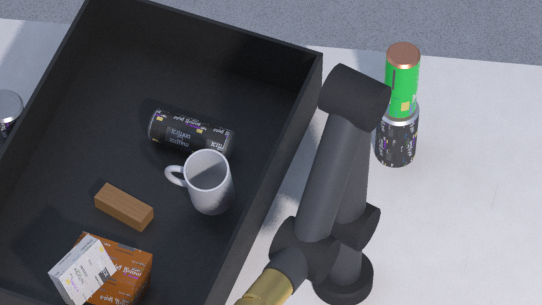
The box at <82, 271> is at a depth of 3.48 metres.
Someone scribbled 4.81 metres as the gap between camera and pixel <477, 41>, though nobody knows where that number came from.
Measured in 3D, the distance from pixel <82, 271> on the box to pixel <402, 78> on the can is 0.57 metres.
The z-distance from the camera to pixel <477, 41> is 4.88 metres.
